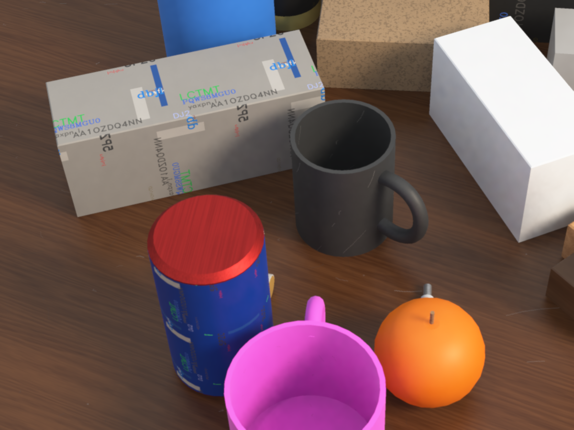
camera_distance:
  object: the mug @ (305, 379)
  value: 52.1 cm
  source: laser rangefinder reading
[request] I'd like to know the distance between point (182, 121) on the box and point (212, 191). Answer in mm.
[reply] 56 mm
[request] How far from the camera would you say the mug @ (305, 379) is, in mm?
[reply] 521 mm
